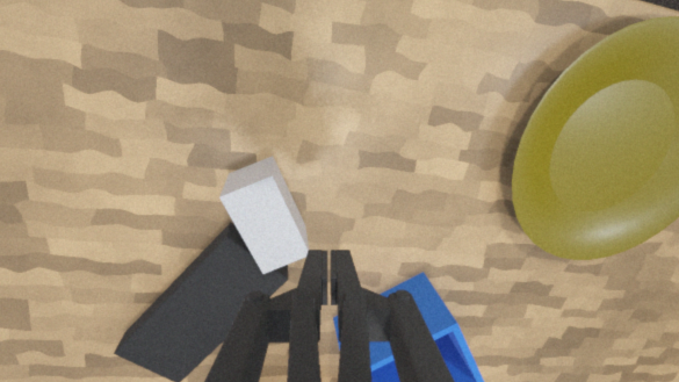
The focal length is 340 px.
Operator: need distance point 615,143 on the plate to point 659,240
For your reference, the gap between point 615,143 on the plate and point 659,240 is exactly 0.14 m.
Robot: 0.14 m
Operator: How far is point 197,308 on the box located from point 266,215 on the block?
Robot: approximately 0.104 m
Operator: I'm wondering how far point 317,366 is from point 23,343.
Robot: approximately 0.322 m
